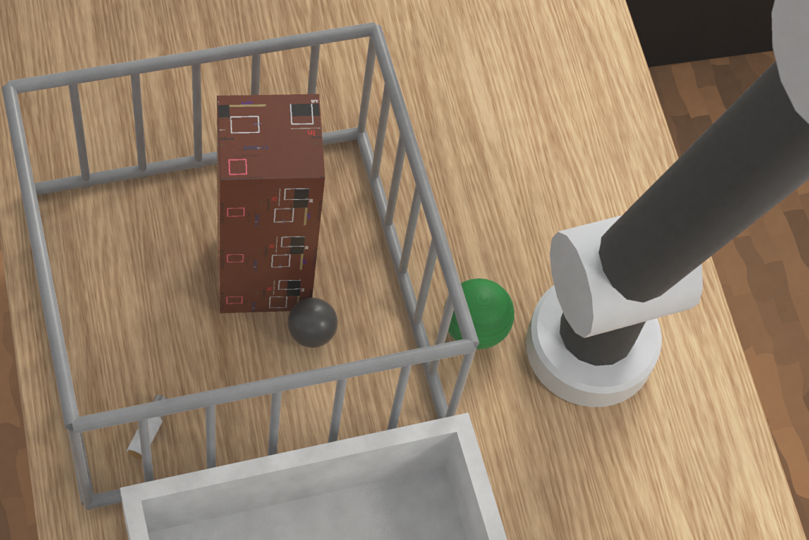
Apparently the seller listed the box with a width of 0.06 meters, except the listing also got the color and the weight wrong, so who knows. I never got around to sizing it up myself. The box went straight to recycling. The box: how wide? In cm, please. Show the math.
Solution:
Distance ≈ 120.5 cm
Edges: (218, 204), (322, 203)
Size in the image = √((322 - 218)² + (204 - 203)²) = 104 px
Focal length ≈ 1690 px
Actual size = distance · size in the image / focal length = 120.5 · 104 / 1690 = 7.4 cm
